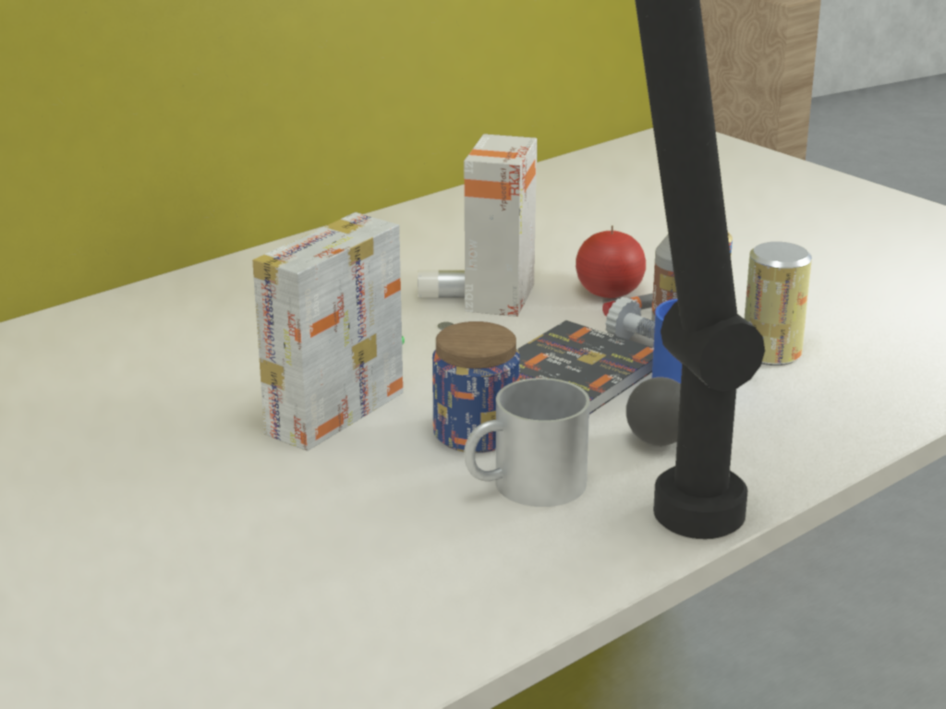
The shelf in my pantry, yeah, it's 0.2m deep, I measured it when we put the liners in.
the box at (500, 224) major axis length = 0.2m
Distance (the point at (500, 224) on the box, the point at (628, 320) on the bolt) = 0.18m
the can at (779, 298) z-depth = 1.68m
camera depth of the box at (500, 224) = 1.78m
